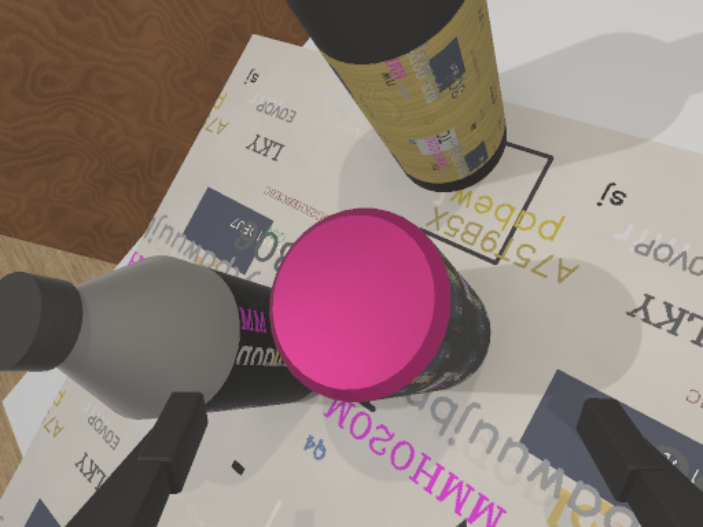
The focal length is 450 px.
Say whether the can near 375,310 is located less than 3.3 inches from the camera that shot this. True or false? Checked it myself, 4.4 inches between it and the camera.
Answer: False
